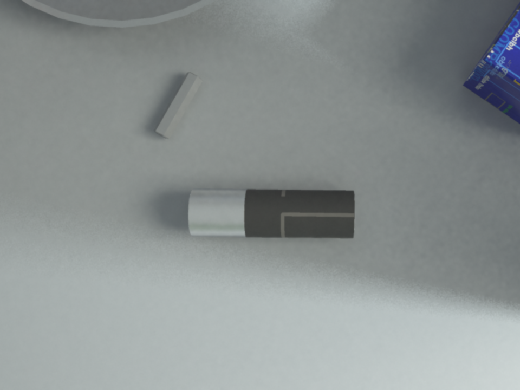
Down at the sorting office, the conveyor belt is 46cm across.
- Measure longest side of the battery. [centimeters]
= 7
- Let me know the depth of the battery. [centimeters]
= 28.3
